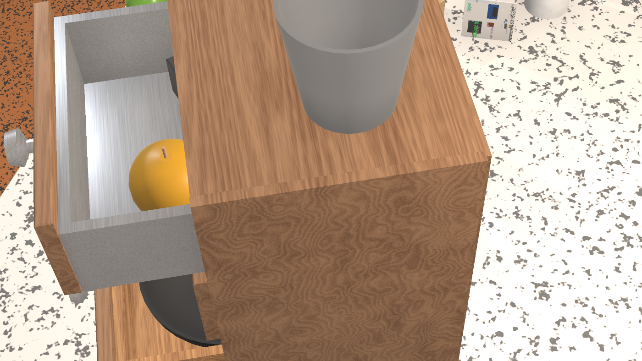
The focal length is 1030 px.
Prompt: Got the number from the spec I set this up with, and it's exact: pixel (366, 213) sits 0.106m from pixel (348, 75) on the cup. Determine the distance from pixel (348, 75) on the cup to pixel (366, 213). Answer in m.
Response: 0.106m

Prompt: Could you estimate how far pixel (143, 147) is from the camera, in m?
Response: 0.782m

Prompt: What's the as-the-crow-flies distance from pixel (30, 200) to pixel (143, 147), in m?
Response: 0.515m

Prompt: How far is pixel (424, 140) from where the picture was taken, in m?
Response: 0.658m

